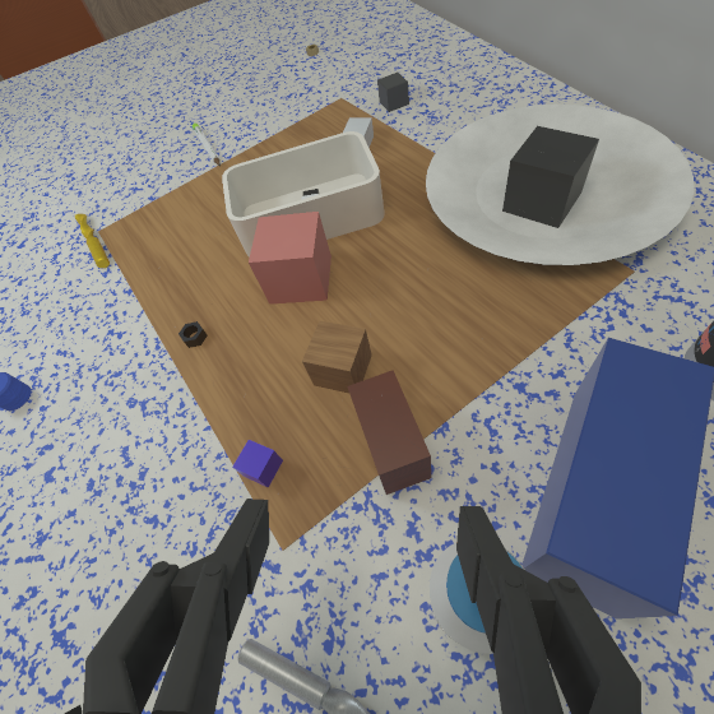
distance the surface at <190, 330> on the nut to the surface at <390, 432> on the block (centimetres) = 21.8
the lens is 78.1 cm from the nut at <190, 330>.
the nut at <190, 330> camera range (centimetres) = 78.1
